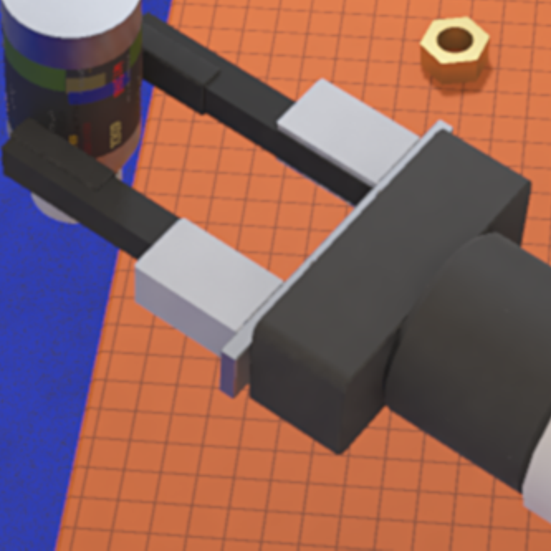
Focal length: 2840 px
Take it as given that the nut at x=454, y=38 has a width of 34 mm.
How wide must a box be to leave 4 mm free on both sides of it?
42 mm
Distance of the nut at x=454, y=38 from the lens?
Around 1443 mm
